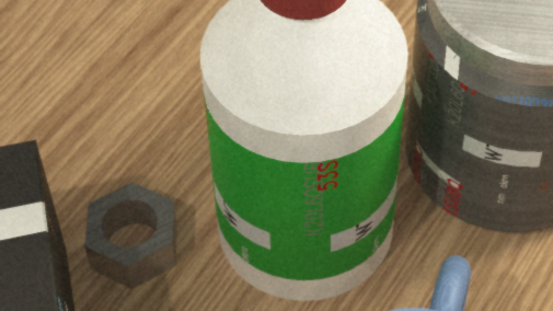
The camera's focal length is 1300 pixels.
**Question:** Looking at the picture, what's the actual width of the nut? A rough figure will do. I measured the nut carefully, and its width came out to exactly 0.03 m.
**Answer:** 0.03 m

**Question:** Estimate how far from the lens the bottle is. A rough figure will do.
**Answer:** around 0.36 m

